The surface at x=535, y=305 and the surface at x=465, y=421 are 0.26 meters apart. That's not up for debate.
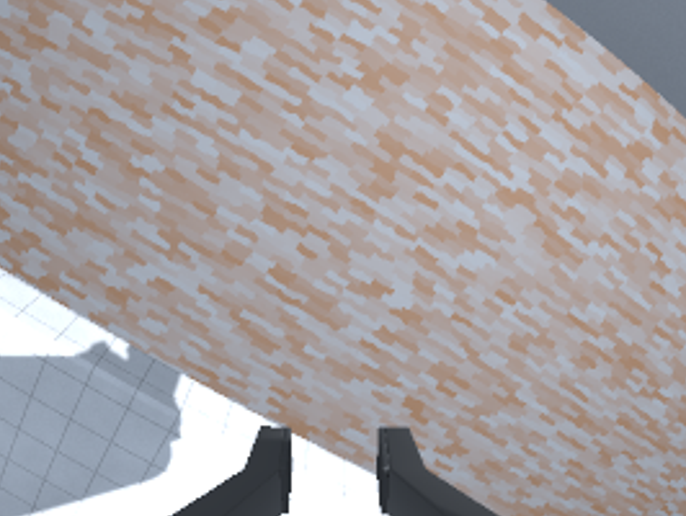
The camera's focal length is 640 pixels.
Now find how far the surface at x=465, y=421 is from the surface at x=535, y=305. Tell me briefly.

Straight-line distance, the surface at x=535, y=305 to the surface at x=465, y=421: 0.26 meters.

